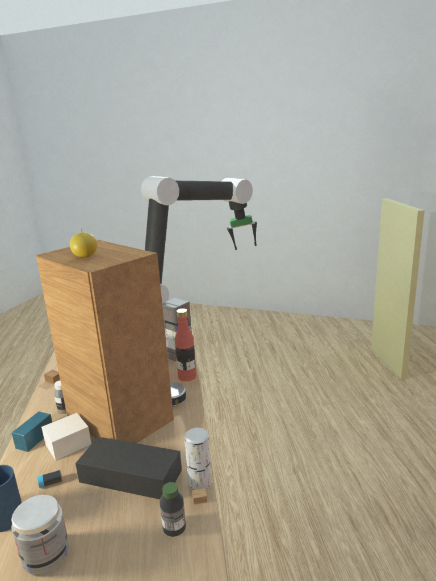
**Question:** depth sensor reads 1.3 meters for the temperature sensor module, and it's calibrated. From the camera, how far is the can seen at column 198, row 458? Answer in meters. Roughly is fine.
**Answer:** Approximately 0.98 meters.

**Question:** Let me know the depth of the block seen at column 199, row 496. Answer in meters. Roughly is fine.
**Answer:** Approximately 0.98 meters.

